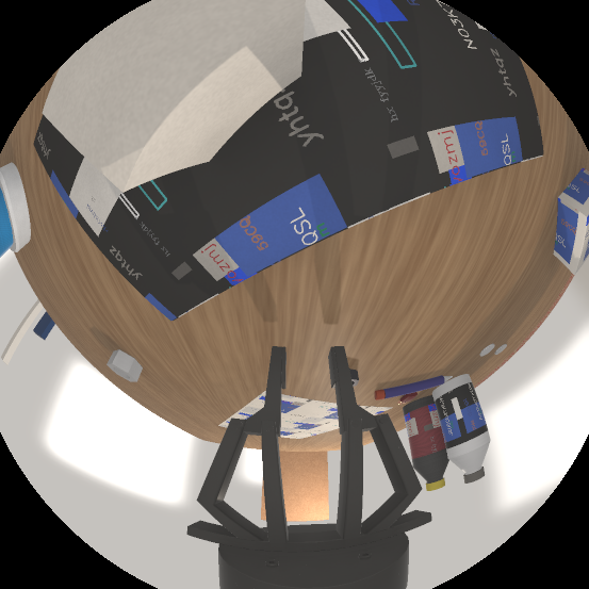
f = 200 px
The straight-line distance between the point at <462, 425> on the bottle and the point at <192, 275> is 0.316 m.
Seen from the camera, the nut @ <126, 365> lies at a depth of 0.161 m.
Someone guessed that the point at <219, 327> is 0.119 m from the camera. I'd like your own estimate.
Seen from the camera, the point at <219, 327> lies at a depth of 0.125 m.
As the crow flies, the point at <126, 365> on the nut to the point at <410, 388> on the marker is 0.318 m.
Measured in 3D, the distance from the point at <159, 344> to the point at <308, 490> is 1.365 m.
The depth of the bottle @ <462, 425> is 0.154 m.
